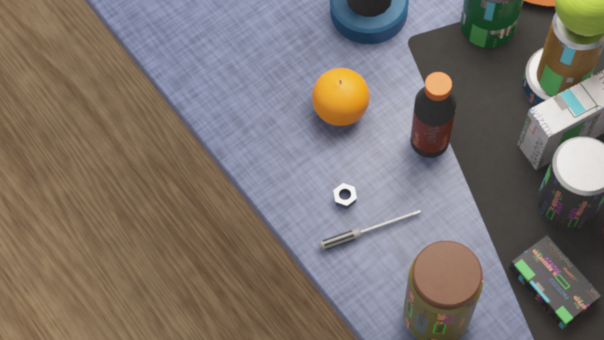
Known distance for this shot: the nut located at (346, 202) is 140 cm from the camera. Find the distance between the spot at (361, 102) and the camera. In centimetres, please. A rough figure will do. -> 142 cm
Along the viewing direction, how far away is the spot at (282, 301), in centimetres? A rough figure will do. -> 214 cm
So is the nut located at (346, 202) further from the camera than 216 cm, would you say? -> no
